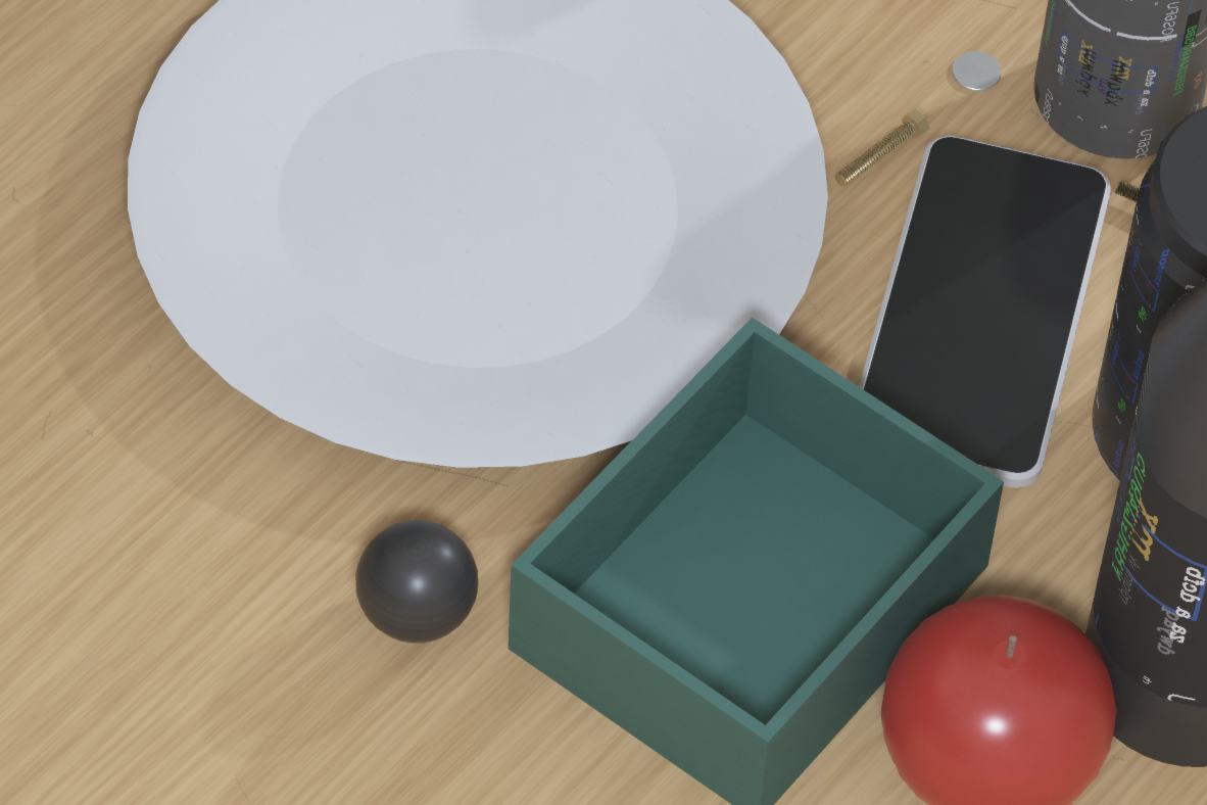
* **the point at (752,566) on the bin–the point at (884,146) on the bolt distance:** 20 centimetres
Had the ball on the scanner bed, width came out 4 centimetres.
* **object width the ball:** 4 centimetres
